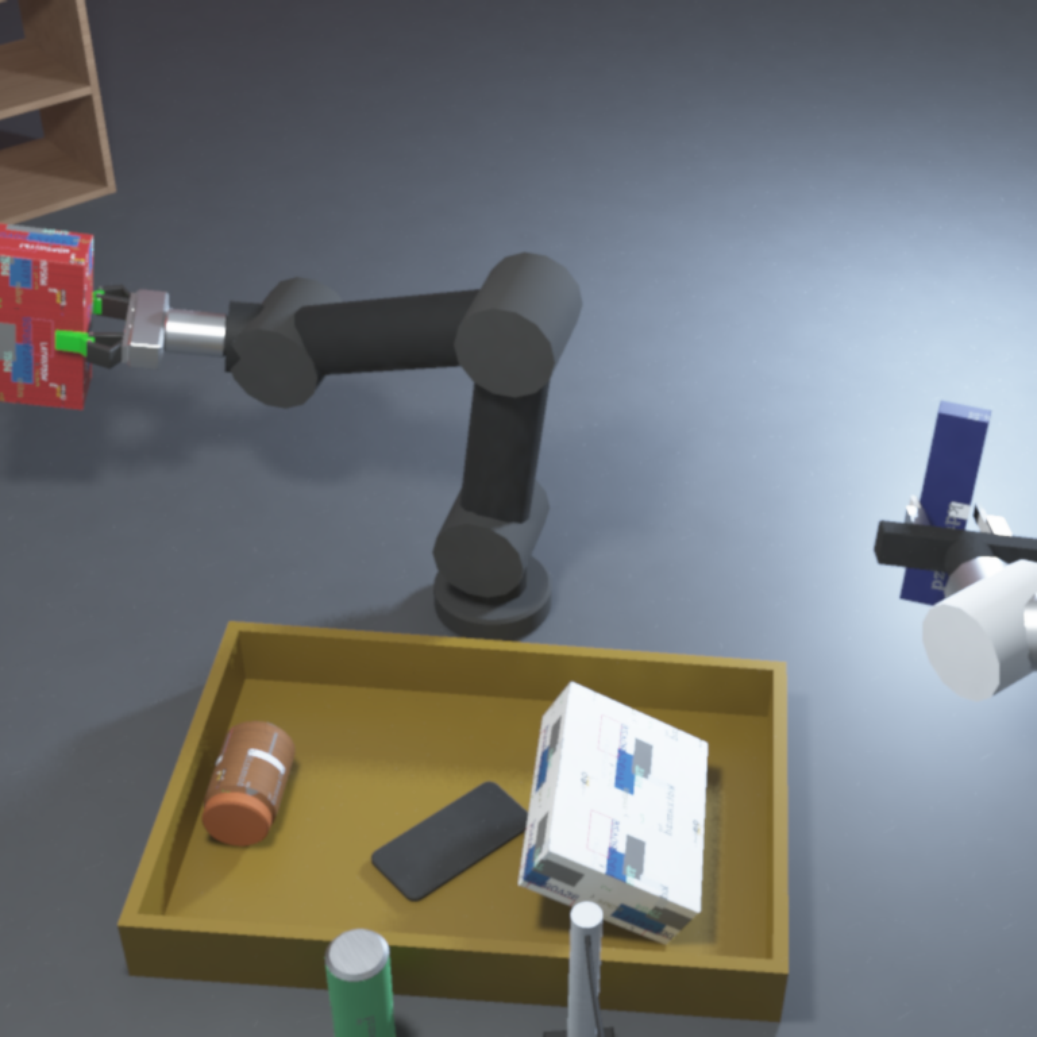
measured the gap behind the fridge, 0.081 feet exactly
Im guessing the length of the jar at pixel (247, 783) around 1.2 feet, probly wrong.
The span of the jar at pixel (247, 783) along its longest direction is 0.4 feet.
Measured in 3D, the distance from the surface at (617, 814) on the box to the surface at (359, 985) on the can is 1 foot.
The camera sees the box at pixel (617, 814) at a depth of 5.3 feet.
